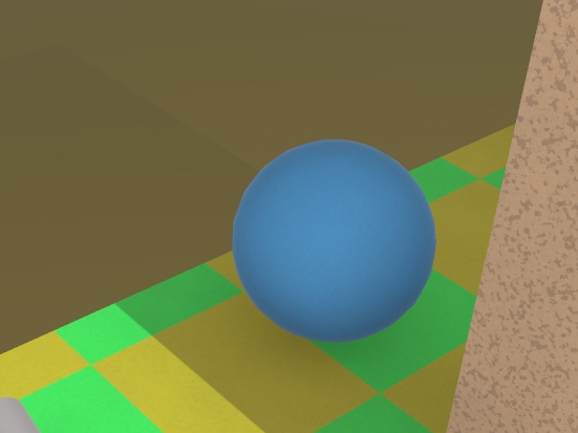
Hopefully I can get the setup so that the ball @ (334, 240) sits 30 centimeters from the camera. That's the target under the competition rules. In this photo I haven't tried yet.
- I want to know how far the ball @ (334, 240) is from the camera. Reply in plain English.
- It's 21.9 centimeters away.
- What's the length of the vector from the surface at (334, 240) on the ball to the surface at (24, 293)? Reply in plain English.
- I'd say 156.1 centimeters.
